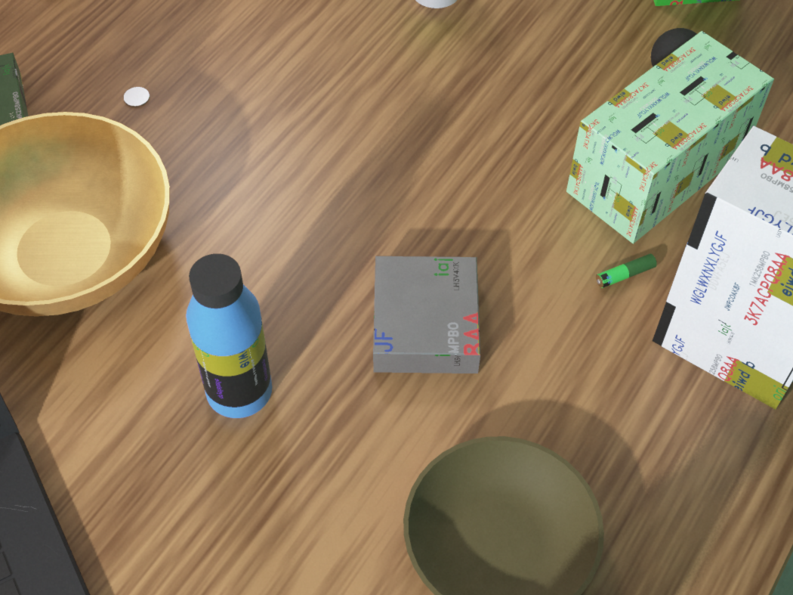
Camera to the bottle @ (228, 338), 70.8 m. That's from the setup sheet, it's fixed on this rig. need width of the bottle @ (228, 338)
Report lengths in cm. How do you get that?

70.8 m can't be right, so I'll go by the picture.
Depth: about 70.8 cm
Endpoints: (192, 344), (262, 327)
Apparent size = sqrt((262 - 192)^2 + (344 - 327)^2) = 72 px
Focal length: about 1170 px
True size = depth * apparent size / focal length = 70.8 * 72 / 1170 = 4.4 cm
